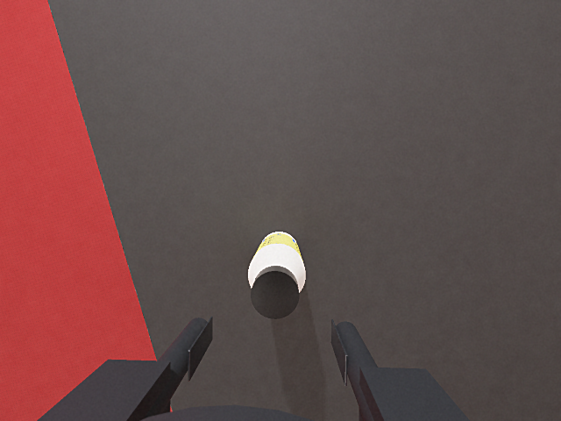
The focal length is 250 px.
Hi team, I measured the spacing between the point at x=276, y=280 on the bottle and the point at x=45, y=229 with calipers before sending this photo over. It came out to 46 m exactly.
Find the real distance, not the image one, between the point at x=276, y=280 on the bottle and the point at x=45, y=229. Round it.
That 46 m doesn't fit this picture. I'd estimate 46 in.
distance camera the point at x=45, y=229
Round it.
36 in.
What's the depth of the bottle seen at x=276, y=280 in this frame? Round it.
6 in.
